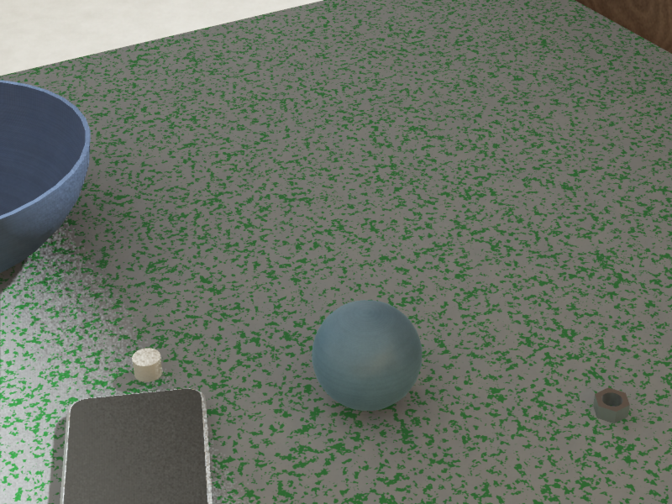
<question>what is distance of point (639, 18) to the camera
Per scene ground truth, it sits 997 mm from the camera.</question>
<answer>997 mm.</answer>
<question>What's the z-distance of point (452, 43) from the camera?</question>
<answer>989 mm.</answer>
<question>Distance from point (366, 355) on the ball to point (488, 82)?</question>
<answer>398 mm.</answer>
